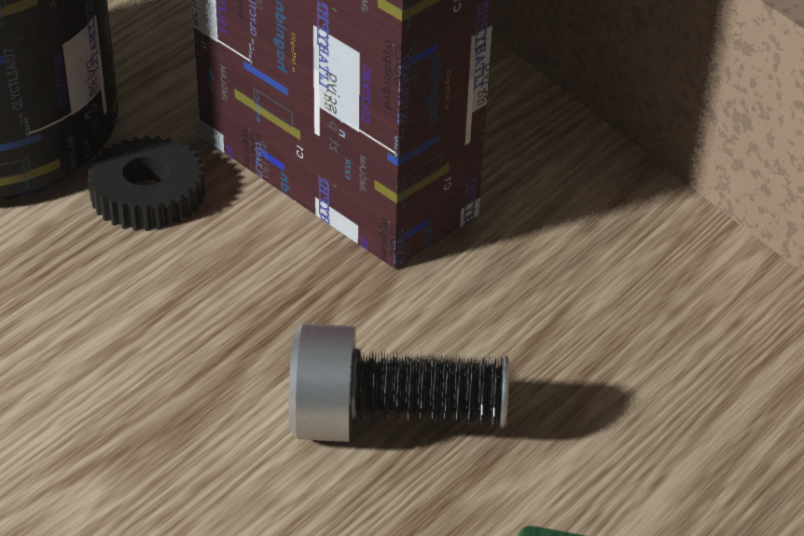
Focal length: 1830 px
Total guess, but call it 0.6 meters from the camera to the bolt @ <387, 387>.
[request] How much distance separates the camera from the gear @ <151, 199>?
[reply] 0.554 meters
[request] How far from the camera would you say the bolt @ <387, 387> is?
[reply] 0.483 meters
